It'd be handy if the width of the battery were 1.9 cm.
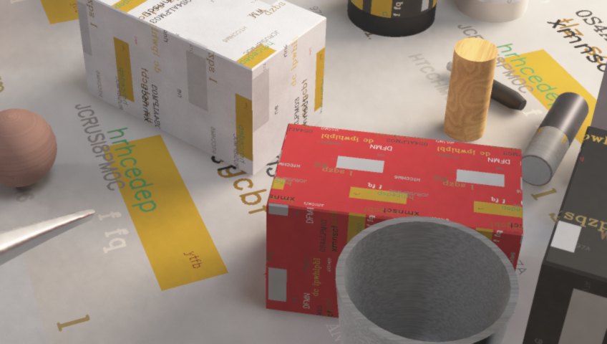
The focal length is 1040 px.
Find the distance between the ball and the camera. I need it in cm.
54.6 centimeters

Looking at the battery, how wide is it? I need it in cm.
2 centimeters

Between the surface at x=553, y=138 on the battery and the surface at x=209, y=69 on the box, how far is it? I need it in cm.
19.7 centimeters

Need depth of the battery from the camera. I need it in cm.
58.5 centimeters

